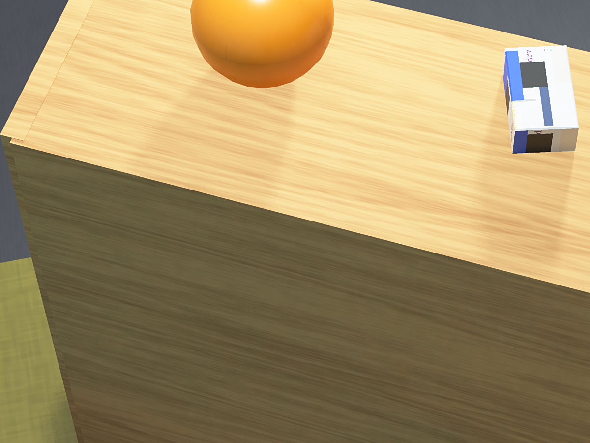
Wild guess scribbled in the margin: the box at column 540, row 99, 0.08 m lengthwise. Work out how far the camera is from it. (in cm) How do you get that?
Physical size ≈ 6.5 cm
Edges: (534, 46), (546, 151)
Size in pixels = √((546 − 534)² + (151 − 46)²) = 106 px
Focal length ≈ 1920 px
Depth = focal length × physical size ÷ size in pixels = 1920 × 6.5 ÷ 106 = 117.7 cm
